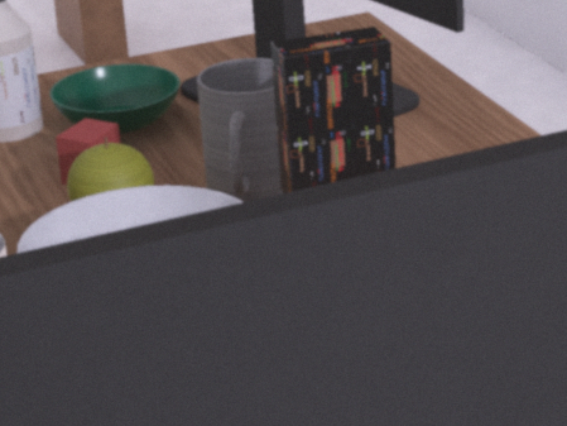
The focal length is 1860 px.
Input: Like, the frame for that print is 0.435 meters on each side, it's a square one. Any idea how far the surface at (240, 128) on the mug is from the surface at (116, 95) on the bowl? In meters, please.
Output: 0.33 meters.
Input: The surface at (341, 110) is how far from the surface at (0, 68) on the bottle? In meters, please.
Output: 0.469 meters.
